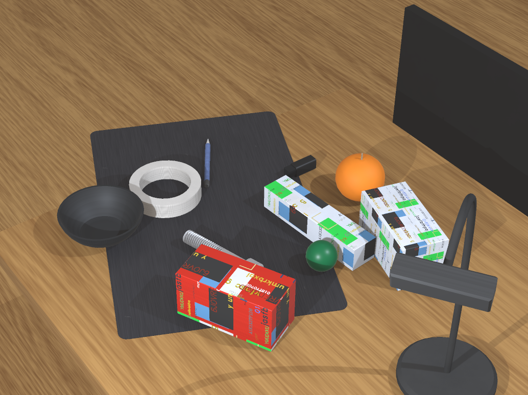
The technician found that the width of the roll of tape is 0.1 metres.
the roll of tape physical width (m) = 0.1
